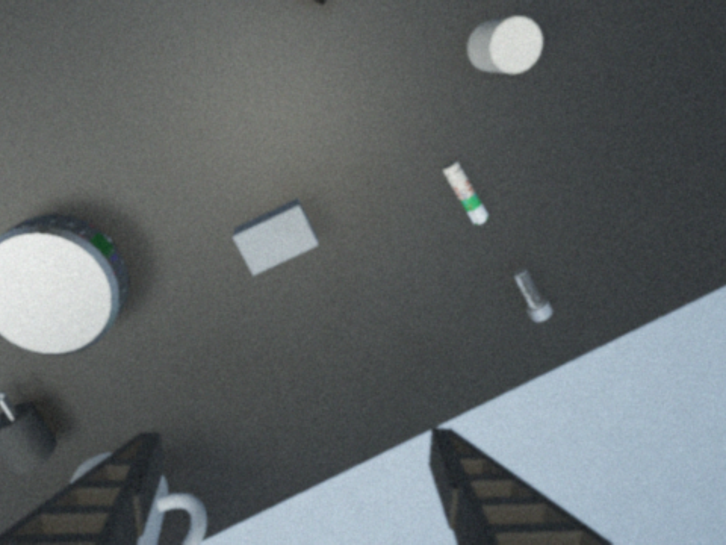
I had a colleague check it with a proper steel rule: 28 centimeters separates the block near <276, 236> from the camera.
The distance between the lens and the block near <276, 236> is 28 centimeters.
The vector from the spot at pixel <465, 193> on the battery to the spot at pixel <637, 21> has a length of 11 centimeters.
